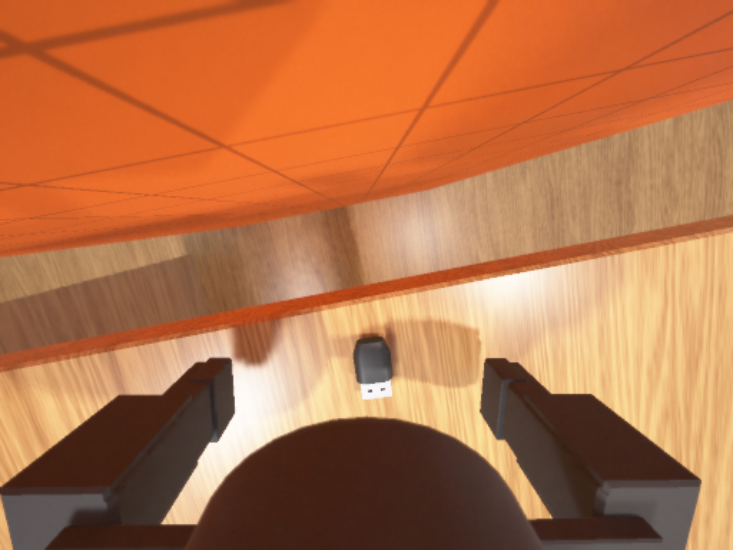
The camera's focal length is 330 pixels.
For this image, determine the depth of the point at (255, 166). About 0.11 meters from the camera.
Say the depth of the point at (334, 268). Around 0.951 meters.
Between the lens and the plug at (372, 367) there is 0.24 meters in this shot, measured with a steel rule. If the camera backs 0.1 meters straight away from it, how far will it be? It works out to 0.34 meters.
